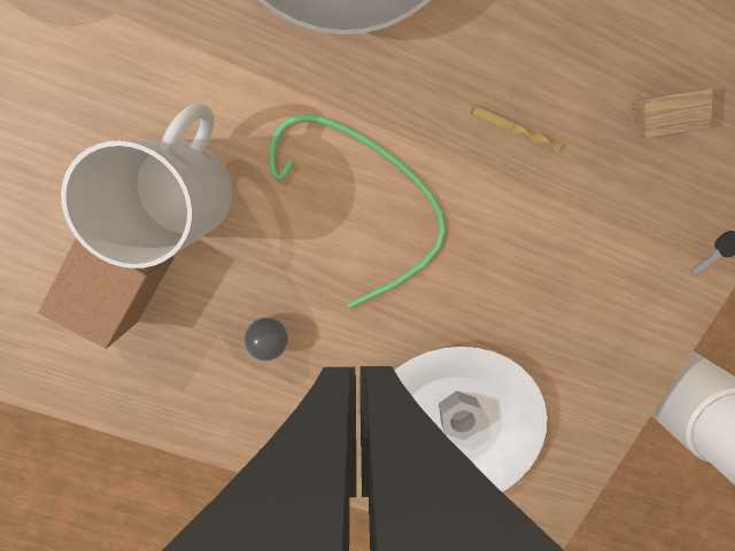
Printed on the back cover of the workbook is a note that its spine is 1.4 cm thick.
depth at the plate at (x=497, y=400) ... 46 cm.
